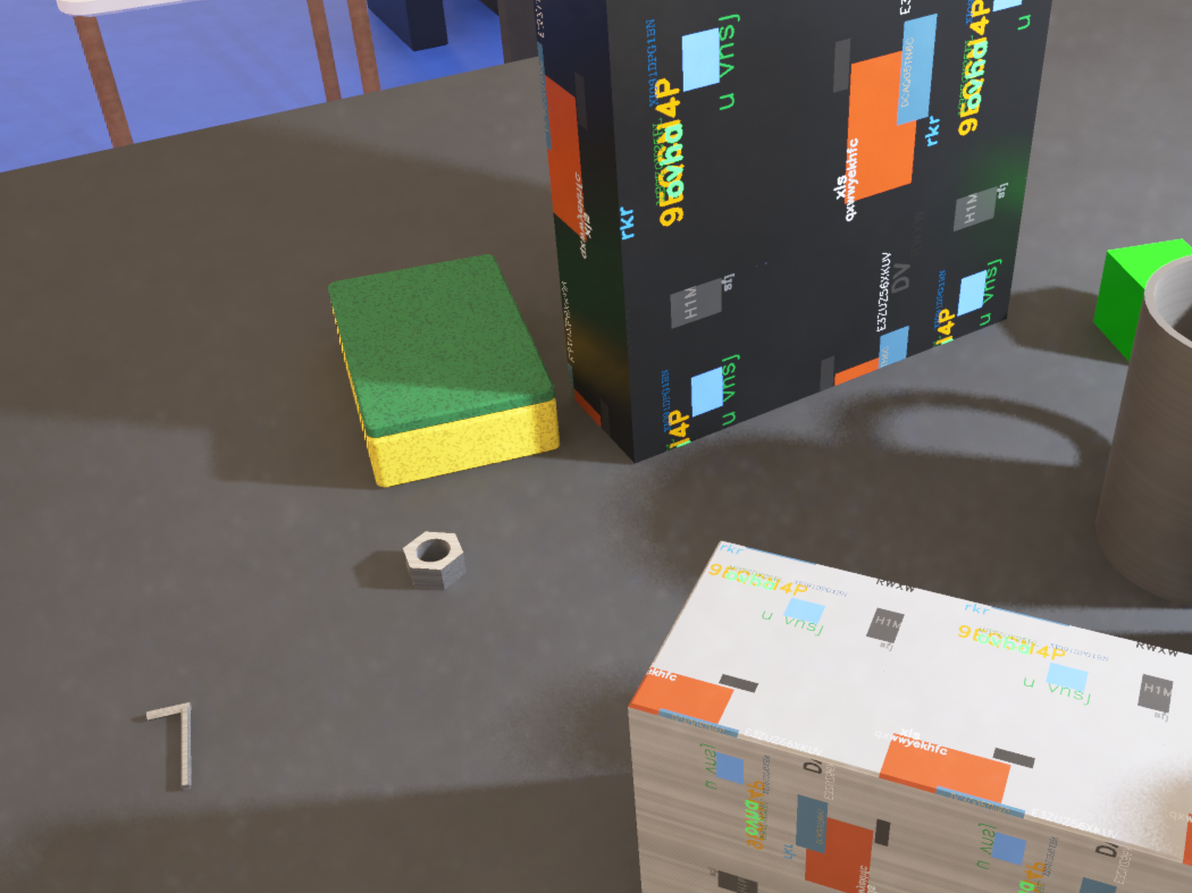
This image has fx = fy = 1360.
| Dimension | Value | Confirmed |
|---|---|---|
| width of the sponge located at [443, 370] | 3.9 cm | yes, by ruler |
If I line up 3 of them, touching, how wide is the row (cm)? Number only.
11.7

